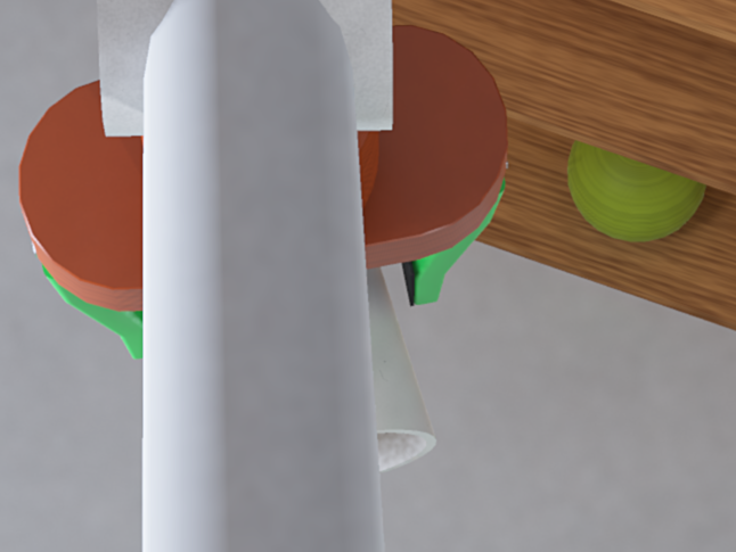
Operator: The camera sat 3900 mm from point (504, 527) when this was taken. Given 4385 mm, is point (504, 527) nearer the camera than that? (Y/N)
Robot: Y
